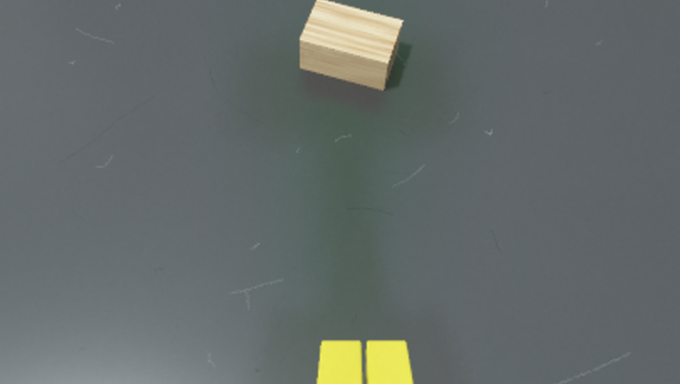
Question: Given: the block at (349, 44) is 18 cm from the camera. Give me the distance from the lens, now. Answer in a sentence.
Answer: That's 18 cm.

